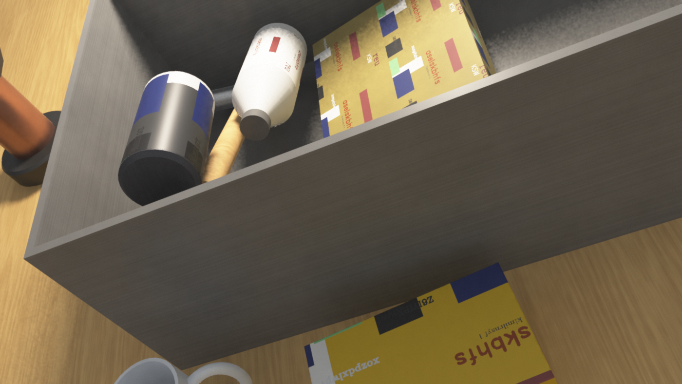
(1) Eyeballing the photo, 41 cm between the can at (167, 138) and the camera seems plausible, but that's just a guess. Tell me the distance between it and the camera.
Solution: Roughly 53.6 cm.
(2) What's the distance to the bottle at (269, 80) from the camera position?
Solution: 69.7 cm or so.
